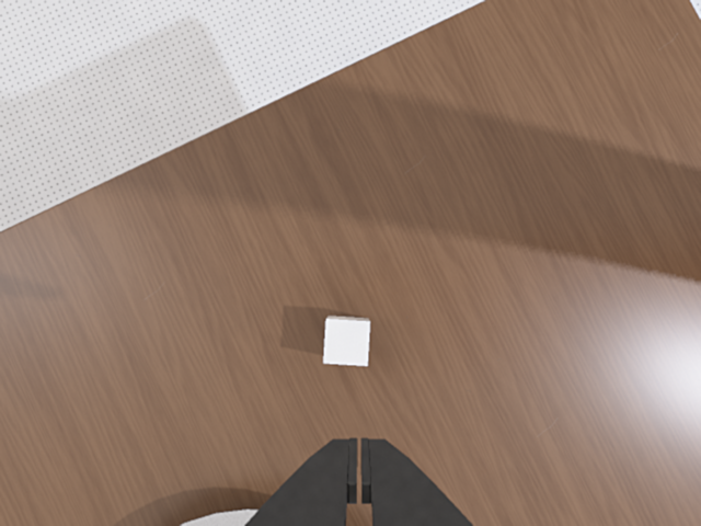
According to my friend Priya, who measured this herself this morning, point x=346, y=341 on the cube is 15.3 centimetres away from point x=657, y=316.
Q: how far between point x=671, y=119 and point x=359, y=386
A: 20.4 centimetres
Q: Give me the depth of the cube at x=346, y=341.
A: 19.3 centimetres
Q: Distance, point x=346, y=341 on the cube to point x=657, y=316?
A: 15.3 centimetres
